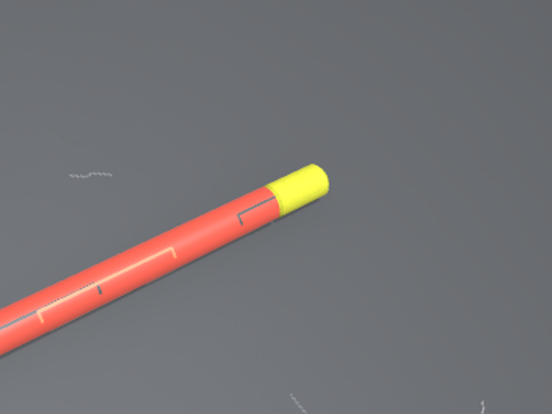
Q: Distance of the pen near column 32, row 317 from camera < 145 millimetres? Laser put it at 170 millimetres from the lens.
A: nope
